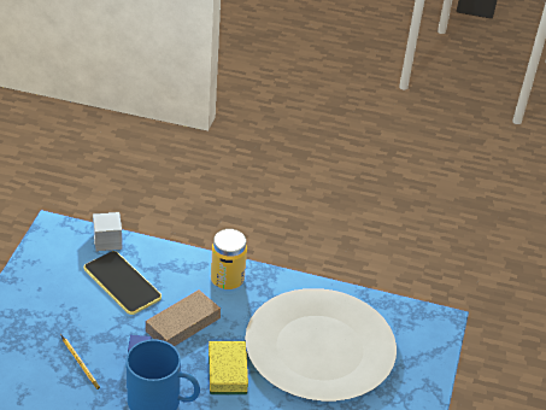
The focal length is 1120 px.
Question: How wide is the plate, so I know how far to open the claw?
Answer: 0.26 m.

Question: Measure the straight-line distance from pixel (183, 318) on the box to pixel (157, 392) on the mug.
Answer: 0.22 m.

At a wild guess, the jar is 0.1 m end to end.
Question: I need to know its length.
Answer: 0.11 m.

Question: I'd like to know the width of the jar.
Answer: 0.06 m.

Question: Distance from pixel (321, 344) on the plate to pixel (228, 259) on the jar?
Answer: 0.23 m.

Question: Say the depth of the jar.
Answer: 2.03 m.

